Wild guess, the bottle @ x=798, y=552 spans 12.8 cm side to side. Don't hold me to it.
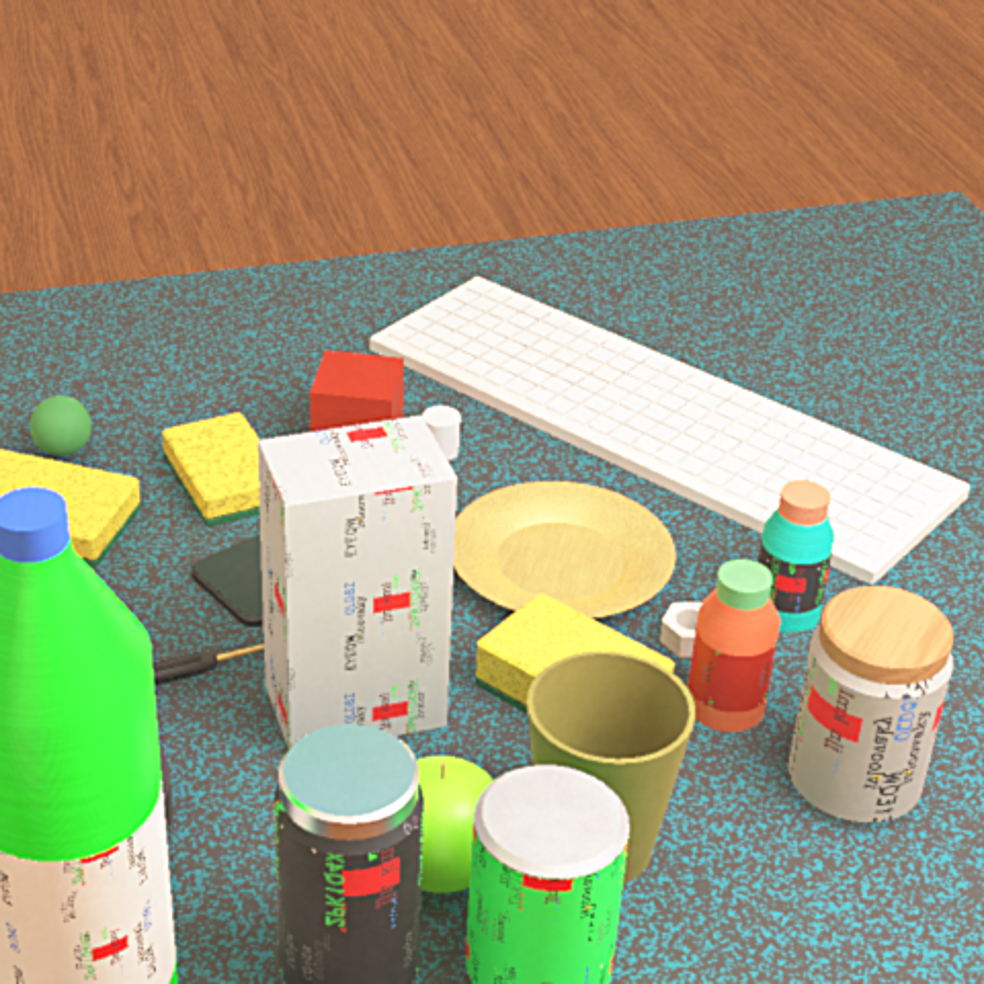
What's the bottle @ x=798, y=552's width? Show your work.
Depth ≈ 114.5 cm
Endpoints: (762, 549), (828, 561)
Span in the image = sqrt((828 - 762)^2 + (561 - 549)^2) = 67 px
Focal length ≈ 1870 px
Real span = depth * span in the image / focal length = 114.5 * 67 / 1870 = 4.1 cm
